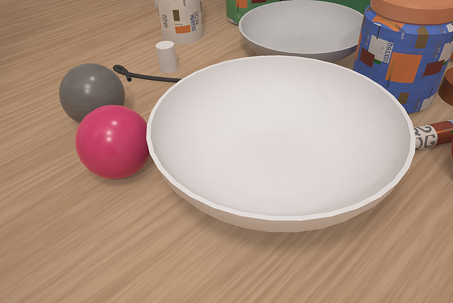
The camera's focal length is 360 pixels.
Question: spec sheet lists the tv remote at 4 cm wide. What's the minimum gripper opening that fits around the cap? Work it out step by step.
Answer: Distance from the camera ≈ 40.3 cm
Endpoints: (158, 58), (175, 55)
Span in pixels = √((175 − 158)² + (58 − 55)²) = 17 px
Physical span = distance from the camera × span in pixels ÷ focal length = 40.3 × 17 ÷ 360 = 1.9 cm
